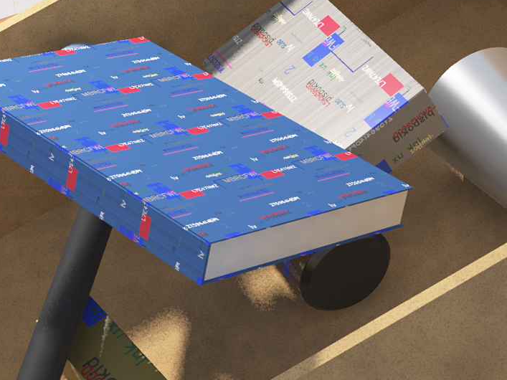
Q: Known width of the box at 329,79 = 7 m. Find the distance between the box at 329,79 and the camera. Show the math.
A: 7 m can't be right, so I'll go by the picture.
True size ≈ 7.5 cm
Edge pixels: (298, 123), (373, 42)
Size in the image = sqrt((373 - 298)^2 + (123 - 42)^2) = 110 px
Focal length ≈ 1820 px
Depth = focal length * true size / size in the image = 1820 * 7.5 / 110 = 124.1 cm
